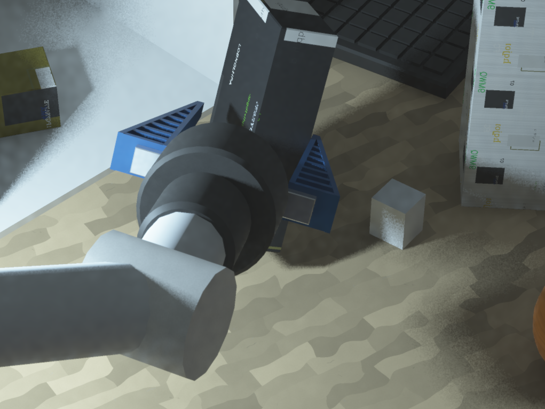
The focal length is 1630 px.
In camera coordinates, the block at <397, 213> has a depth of 109 cm.
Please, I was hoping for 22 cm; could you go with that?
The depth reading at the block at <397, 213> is 109 cm.
